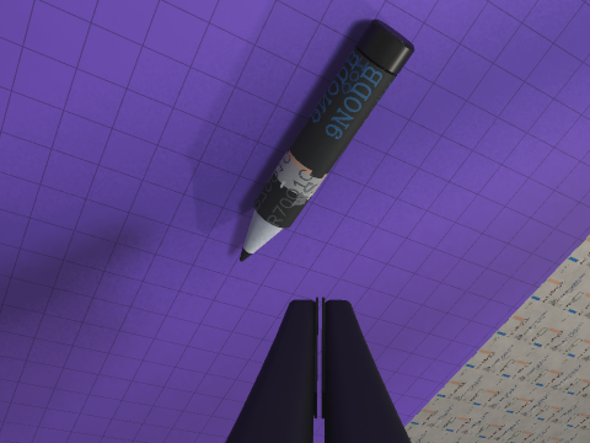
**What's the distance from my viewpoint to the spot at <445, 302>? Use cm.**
Estimated at 29.5 centimeters.

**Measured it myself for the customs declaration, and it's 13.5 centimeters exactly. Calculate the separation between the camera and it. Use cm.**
The stated value is 13.5 centimeters.

